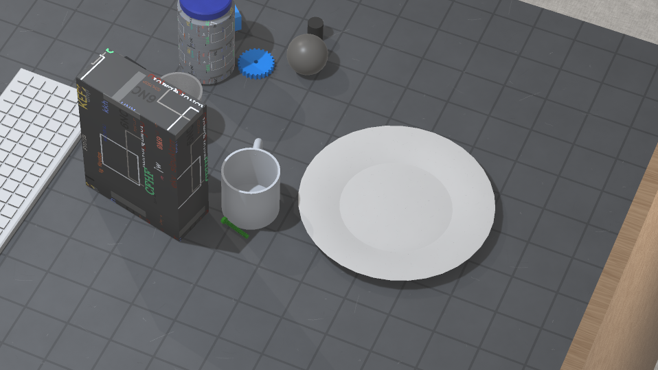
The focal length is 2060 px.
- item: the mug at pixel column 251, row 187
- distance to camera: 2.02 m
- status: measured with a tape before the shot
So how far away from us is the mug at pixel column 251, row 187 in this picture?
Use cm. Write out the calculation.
Depth ≈ 202.0 cm (your figure)
So the depth is 202.0 cm.
